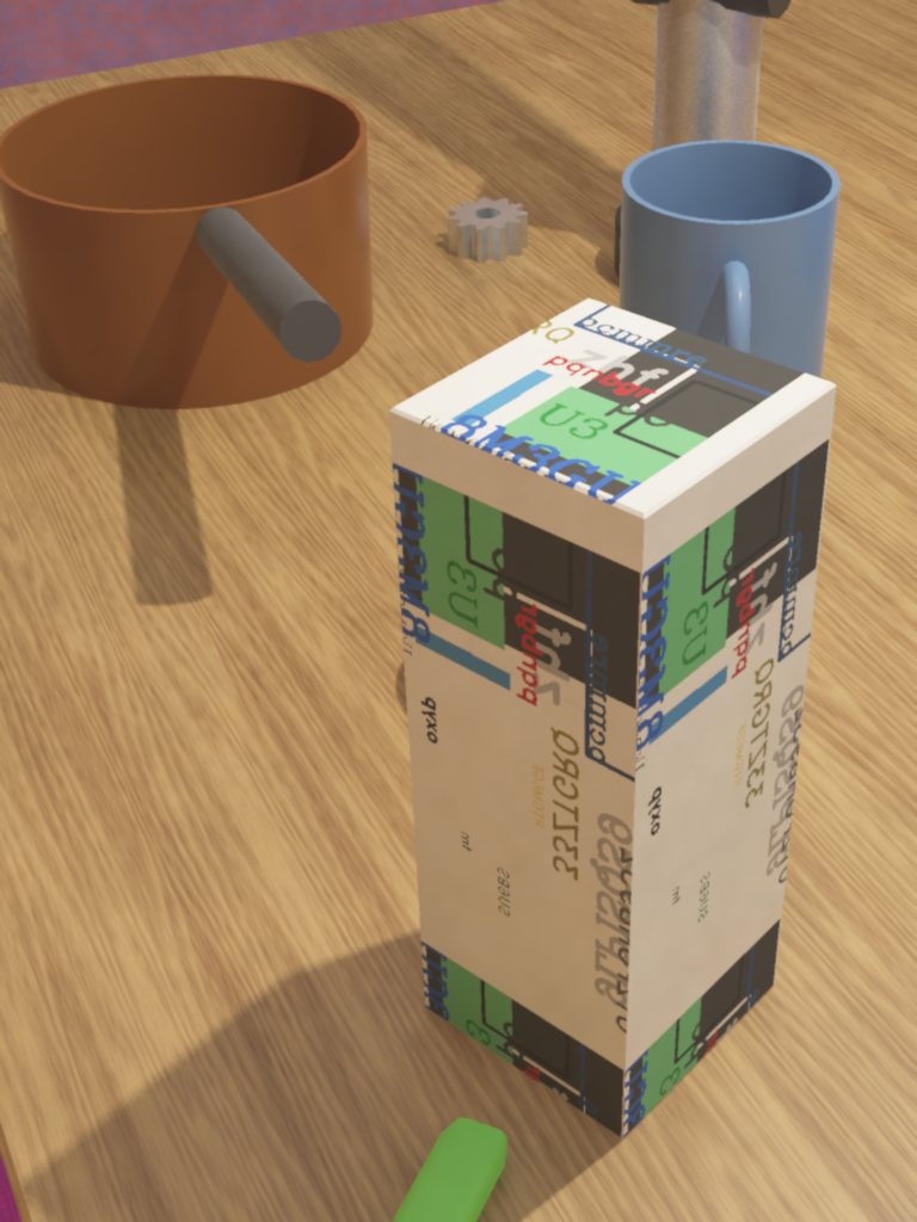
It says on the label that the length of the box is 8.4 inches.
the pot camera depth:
30.9 inches
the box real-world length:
8.4 inches
